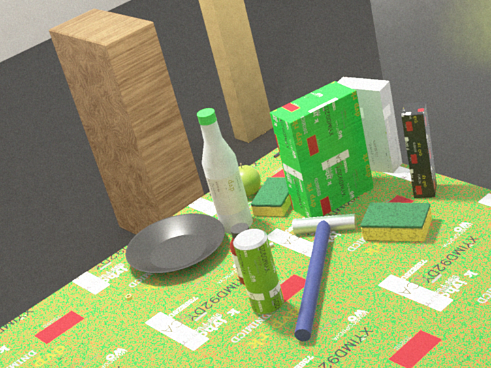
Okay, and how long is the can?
Approximately 0.14 metres
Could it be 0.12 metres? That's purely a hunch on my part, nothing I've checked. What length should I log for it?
Approximately 0.14 metres
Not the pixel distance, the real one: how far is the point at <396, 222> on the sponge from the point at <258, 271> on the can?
Approximately 0.27 metres
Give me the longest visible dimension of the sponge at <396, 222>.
Approximately 0.12 metres
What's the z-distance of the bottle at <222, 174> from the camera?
Approximately 1.65 metres
